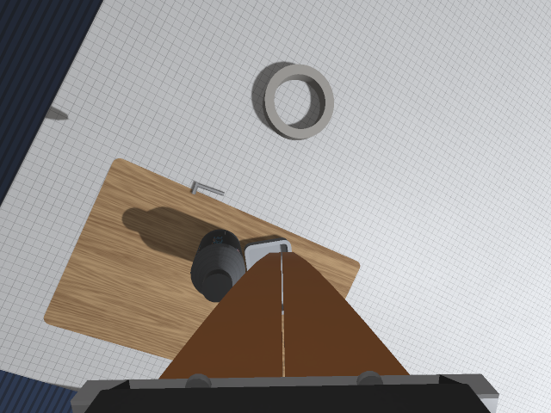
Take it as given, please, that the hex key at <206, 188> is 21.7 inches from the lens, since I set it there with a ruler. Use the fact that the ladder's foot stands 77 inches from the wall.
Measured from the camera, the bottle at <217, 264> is 16 inches away.
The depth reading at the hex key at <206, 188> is 21.7 inches.
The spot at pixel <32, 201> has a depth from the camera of 20 inches.
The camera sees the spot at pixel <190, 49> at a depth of 20.7 inches.
